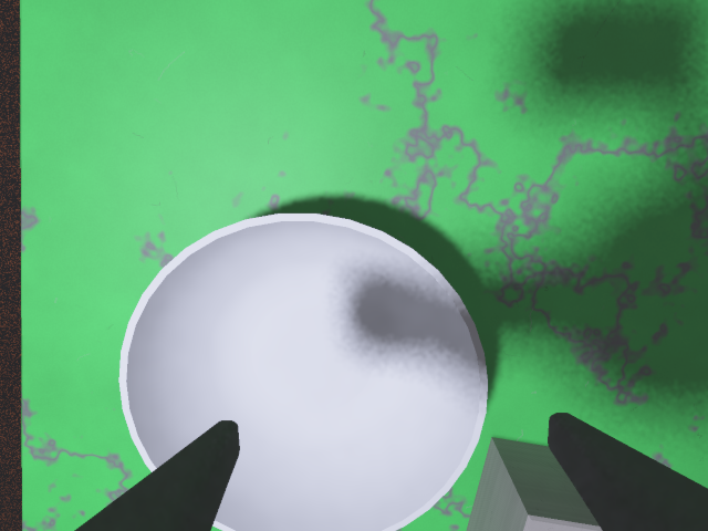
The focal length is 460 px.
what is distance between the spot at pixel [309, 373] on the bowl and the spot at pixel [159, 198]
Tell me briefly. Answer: Looks like 4.3 inches.
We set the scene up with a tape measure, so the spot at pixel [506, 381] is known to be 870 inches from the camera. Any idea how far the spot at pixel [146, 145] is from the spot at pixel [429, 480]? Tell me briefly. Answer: Roughly 7.7 inches.
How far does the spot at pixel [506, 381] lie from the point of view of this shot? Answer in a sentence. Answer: About 9.1 inches, going by the photo. Is 870 inches a typo?
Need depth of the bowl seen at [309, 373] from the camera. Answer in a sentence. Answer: The camera is 8.9 inches from the bowl seen at [309, 373].
